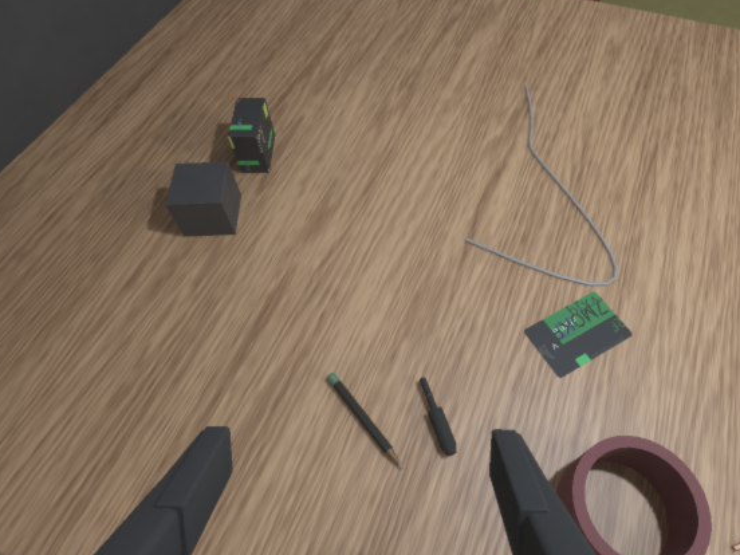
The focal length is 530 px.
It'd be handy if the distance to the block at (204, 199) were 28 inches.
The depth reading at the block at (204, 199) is 20.4 inches.
